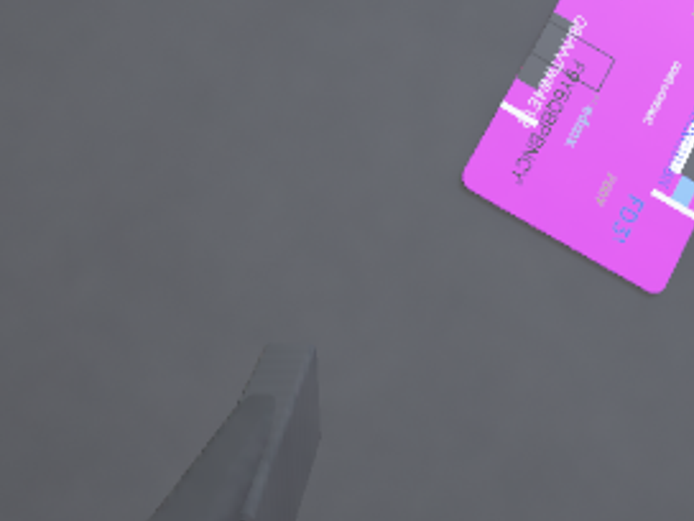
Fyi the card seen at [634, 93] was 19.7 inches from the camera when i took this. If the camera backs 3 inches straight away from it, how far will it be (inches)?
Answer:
22.7 inches
